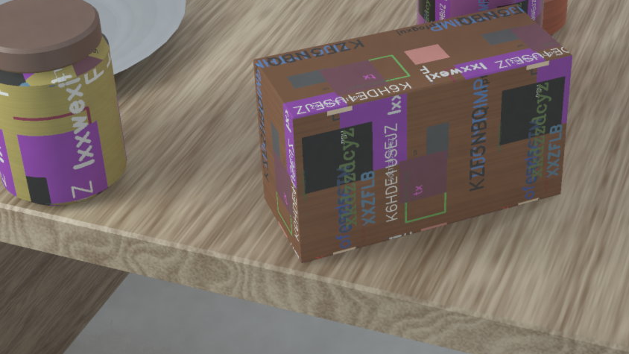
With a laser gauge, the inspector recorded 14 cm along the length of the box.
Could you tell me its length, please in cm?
14 cm
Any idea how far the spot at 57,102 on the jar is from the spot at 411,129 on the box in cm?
16 cm
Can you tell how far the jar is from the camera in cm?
54 cm
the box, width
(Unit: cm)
9 cm
